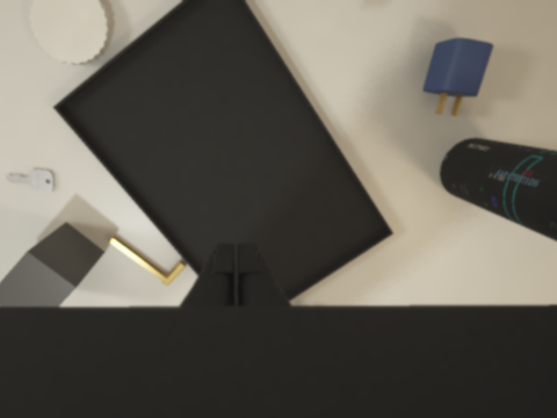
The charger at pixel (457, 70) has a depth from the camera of 275 mm.
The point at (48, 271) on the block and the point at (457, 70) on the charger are 327 mm apart.
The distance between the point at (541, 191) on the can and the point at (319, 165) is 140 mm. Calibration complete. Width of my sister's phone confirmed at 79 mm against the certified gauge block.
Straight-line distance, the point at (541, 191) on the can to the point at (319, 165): 140 mm.
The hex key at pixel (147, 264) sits 297 mm from the camera.
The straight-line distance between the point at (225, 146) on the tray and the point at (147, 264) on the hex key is 117 mm.
